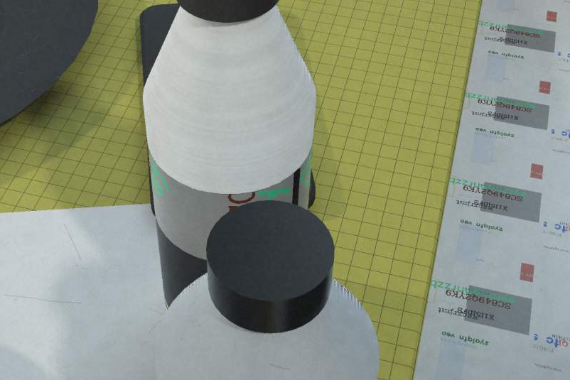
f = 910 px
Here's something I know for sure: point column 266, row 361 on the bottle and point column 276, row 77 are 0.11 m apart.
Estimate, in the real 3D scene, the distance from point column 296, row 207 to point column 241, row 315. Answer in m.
0.039 m.

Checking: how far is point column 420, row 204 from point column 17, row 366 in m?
0.243 m.

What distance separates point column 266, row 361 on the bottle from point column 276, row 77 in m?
0.11 m.

